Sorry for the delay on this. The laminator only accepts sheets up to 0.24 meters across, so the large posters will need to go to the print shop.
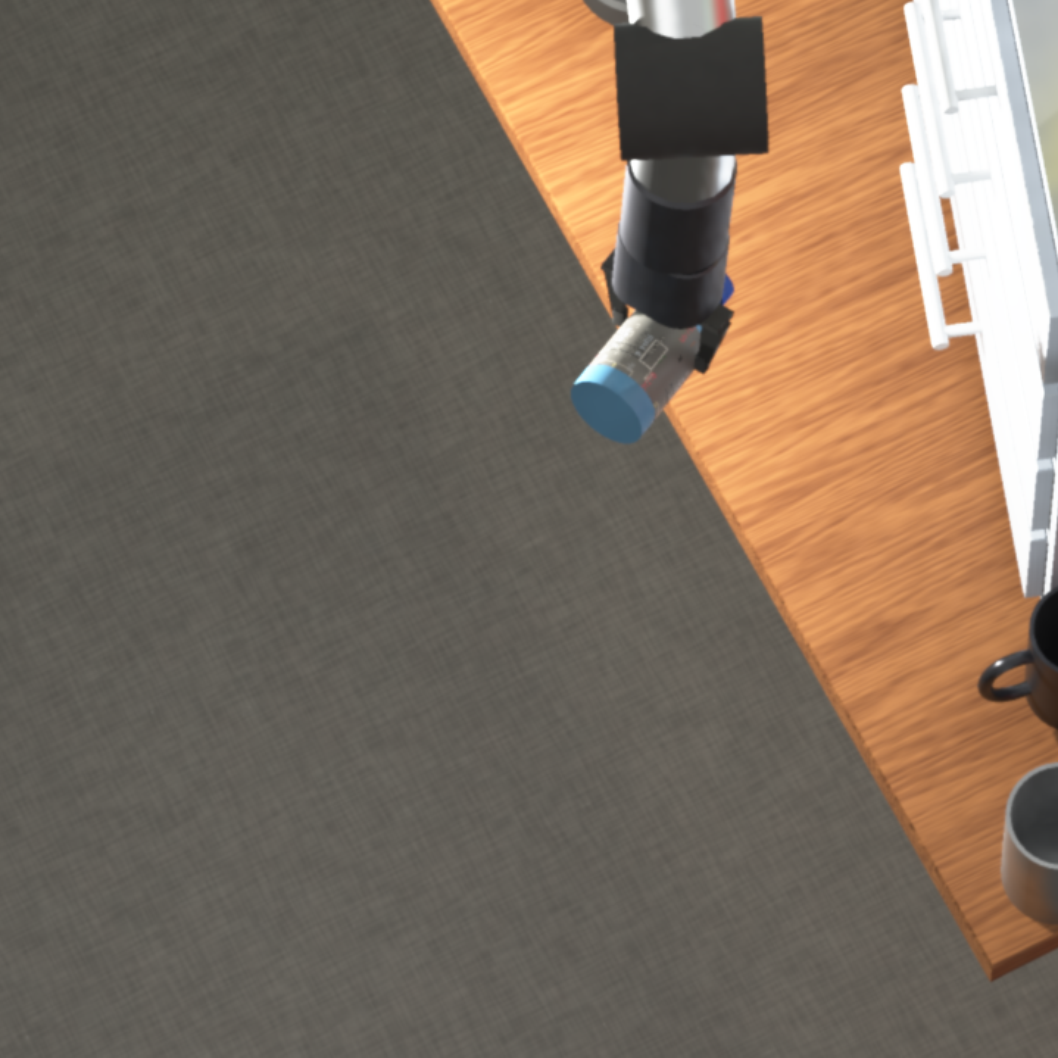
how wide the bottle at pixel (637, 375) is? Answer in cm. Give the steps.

Distance from the camera ≈ 323.6 cm
Edge pixels: (607, 346), (671, 397)
Size in the image = sqrt((671 - 607)^2 + (397 - 346)^2) = 82 px
Focal length ≈ 5290 px
Physical size = distance from the camera * size in the image / focal length = 323.6 * 82 / 5290 = 5.0 cm
